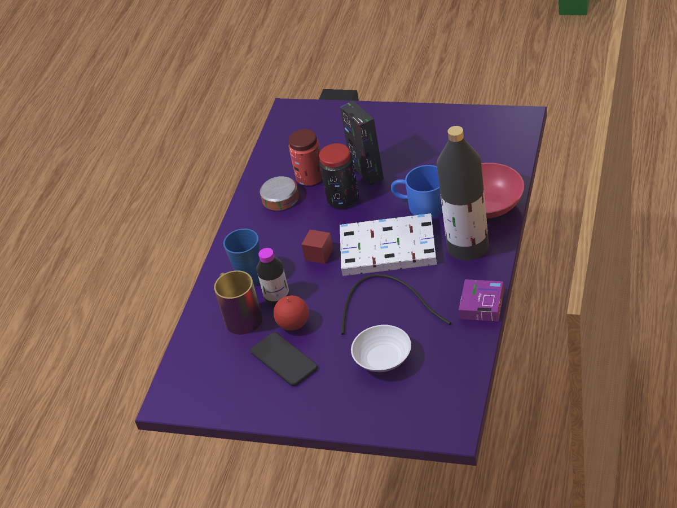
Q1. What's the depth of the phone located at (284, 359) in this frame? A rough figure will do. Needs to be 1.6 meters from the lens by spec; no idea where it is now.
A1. 2.5 meters

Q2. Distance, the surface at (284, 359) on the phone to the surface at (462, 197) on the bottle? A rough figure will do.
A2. 0.5 meters

